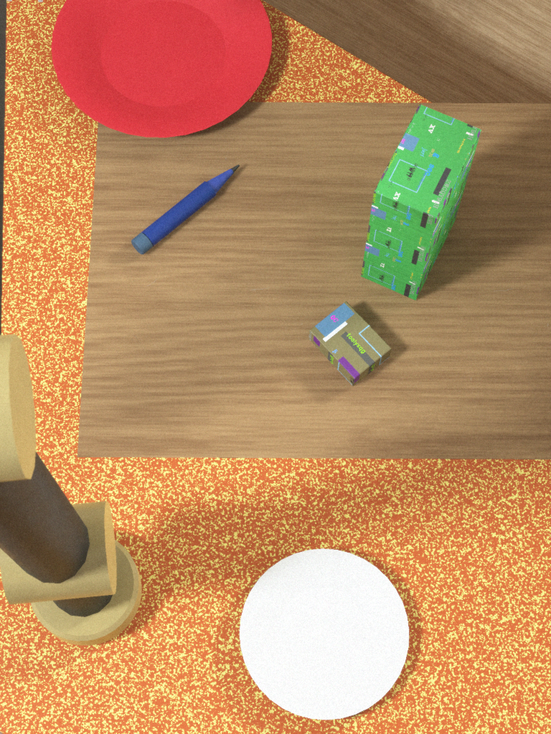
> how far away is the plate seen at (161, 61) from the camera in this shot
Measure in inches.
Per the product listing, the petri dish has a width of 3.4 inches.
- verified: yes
Somewhere near 52.8 inches.
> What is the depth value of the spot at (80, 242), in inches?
It's roughly 50 inches from the lens.
